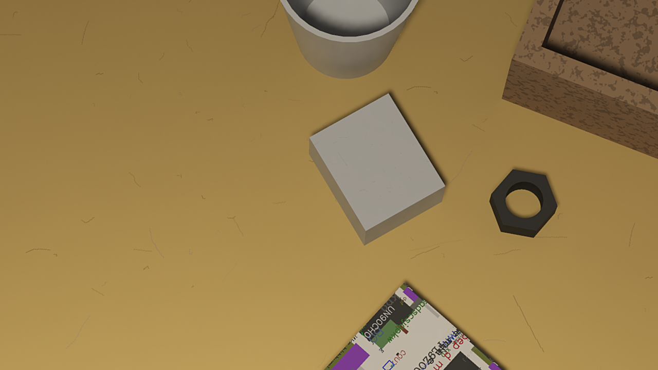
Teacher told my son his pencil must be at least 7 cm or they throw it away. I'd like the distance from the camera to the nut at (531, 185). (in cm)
around 150 cm

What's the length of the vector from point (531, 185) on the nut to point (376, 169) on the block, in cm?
around 9 cm

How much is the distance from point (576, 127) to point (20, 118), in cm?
around 31 cm

